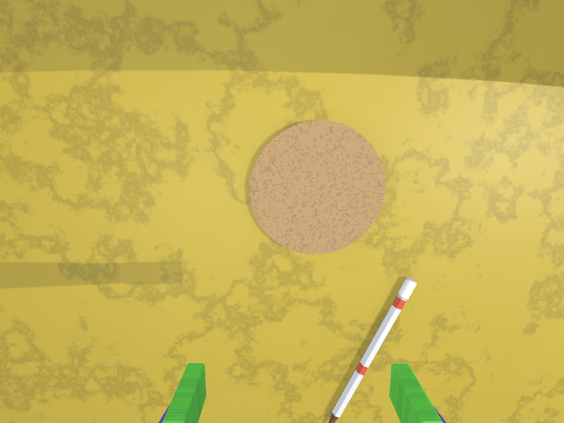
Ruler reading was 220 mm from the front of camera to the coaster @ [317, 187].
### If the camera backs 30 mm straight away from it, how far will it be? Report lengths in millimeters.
250 mm

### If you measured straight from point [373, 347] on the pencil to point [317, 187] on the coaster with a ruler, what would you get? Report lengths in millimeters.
136 mm

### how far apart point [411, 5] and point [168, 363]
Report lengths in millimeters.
306 mm

